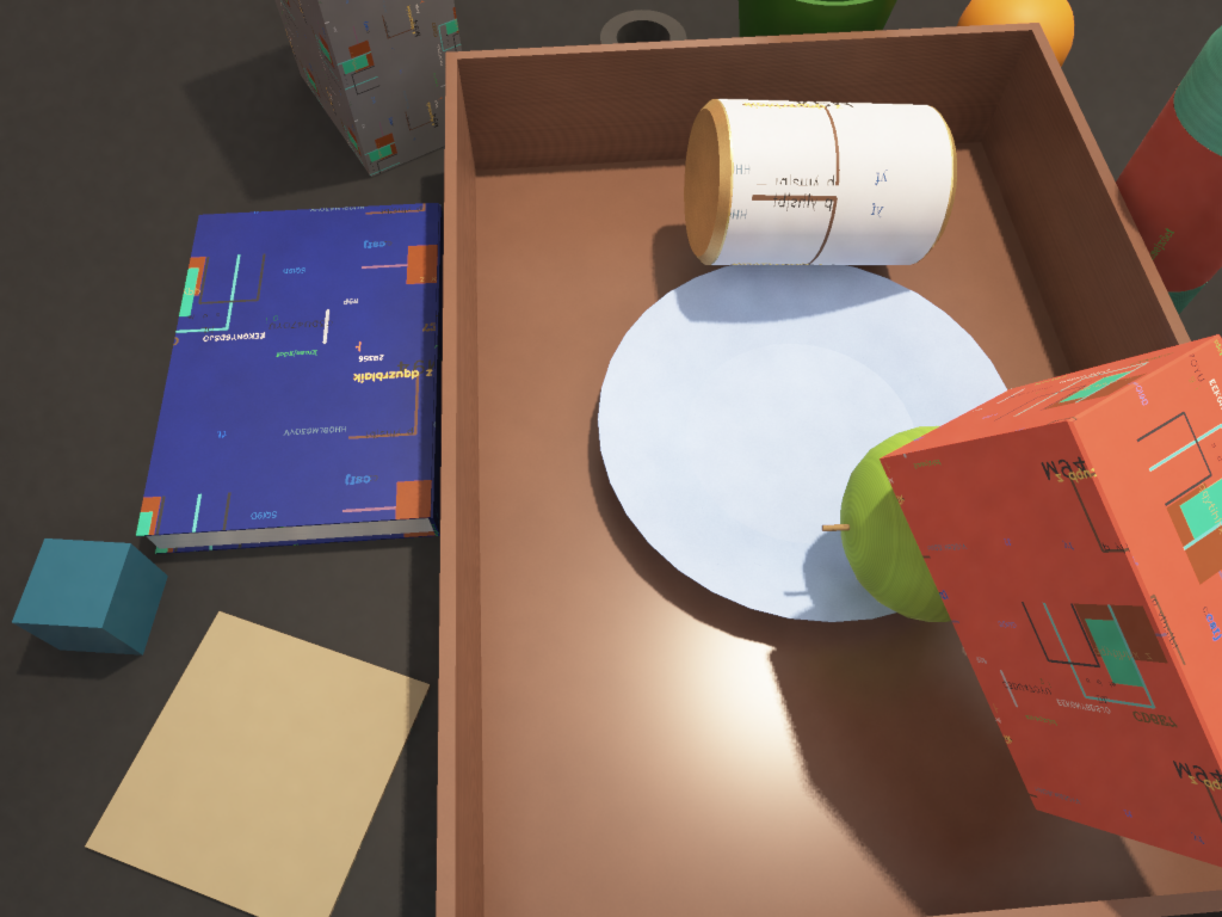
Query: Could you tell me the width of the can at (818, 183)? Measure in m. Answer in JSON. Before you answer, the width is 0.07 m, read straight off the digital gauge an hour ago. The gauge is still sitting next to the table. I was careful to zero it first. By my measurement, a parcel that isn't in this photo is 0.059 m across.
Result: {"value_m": 0.07}
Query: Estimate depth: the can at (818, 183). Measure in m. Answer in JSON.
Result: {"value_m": 0.394}
